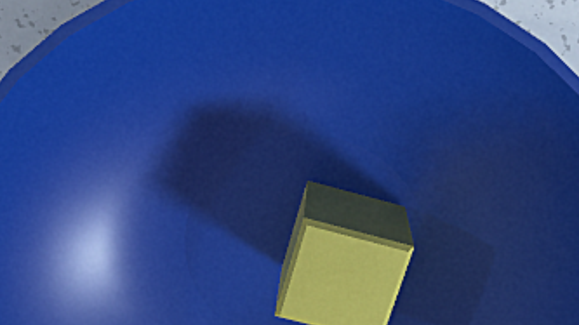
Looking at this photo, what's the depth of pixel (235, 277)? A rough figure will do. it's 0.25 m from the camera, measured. 0.25 m
